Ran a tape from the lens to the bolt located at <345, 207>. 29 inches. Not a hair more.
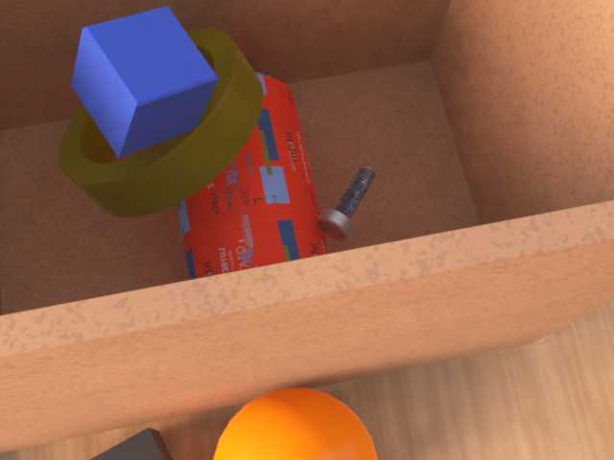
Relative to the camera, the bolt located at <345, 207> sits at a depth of 29 inches.
